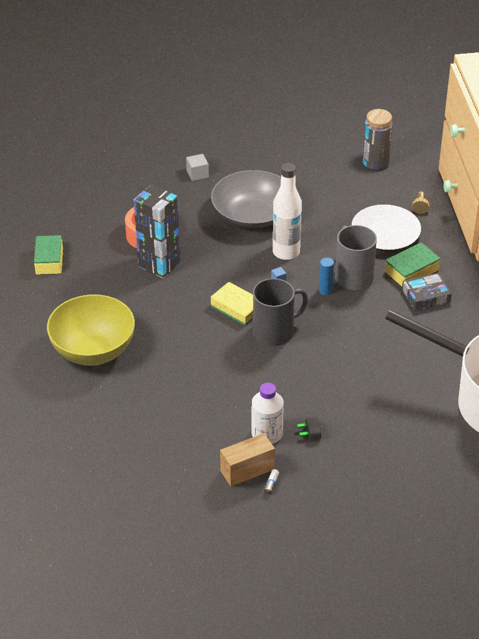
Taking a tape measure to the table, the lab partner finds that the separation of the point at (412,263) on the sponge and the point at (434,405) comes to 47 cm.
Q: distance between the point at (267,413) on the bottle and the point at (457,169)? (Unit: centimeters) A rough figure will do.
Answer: about 101 cm
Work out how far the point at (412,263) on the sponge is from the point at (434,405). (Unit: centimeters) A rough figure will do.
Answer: 47 cm
